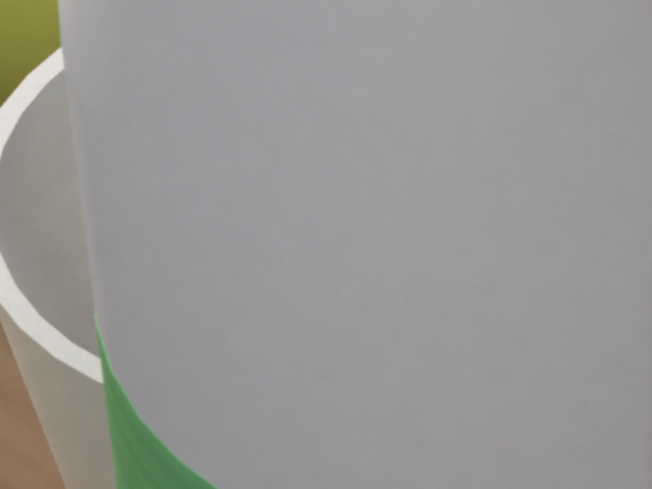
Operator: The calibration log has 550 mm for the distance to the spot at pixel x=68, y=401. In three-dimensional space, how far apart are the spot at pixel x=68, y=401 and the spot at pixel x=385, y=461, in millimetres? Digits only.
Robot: 161
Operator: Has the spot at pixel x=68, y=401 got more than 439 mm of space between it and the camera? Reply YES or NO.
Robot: YES
